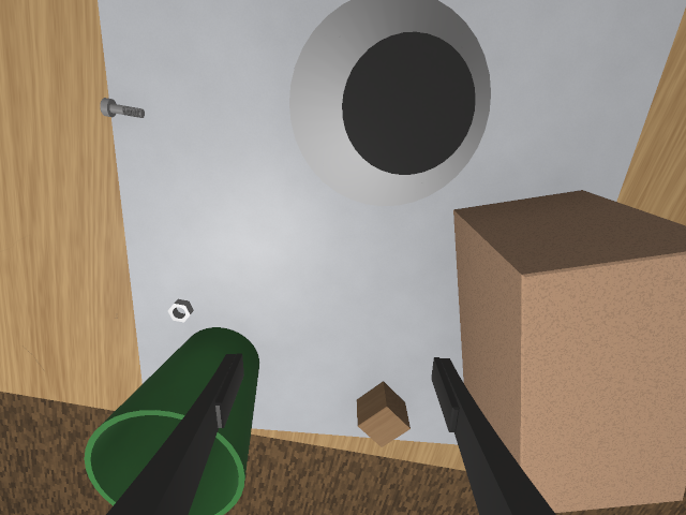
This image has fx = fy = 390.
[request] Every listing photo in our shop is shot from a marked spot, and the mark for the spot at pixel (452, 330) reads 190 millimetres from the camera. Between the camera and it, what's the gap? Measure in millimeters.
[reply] The camera is 190 millimetres from the spot at pixel (452, 330).
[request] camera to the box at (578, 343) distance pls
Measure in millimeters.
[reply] Depth: 109 millimetres.
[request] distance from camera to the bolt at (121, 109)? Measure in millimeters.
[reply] 150 millimetres from the camera.
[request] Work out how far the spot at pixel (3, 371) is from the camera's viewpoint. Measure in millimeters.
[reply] It's 203 millimetres away.
